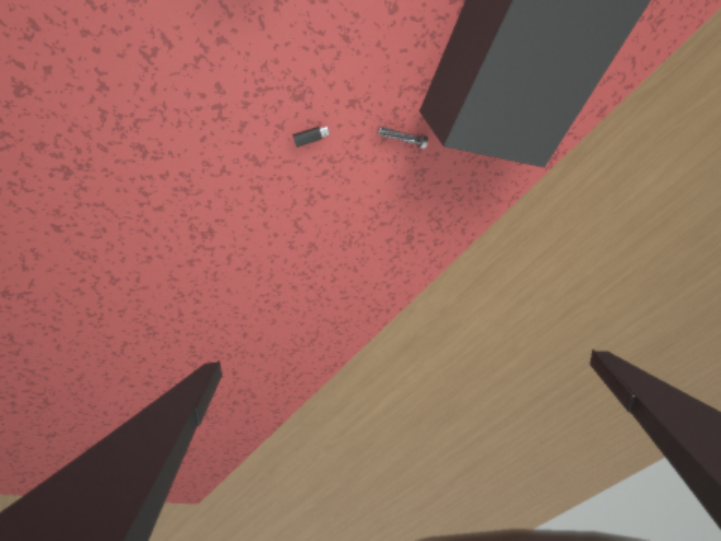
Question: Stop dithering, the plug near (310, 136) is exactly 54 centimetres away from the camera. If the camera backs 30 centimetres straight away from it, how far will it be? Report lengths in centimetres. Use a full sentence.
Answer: That comes to 84 centimetres.

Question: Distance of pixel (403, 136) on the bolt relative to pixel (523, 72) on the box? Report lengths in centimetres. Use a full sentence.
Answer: A straight line from pixel (523, 72) on the box to pixel (403, 136) on the bolt would be 15.2 centimetres long.

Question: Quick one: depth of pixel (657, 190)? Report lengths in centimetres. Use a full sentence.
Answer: Pixel (657, 190) is at a depth of 222.7 centimetres.

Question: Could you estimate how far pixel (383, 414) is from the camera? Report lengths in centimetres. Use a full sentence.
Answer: Seen from the camera, pixel (383, 414) lies at a depth of 310.1 centimetres.

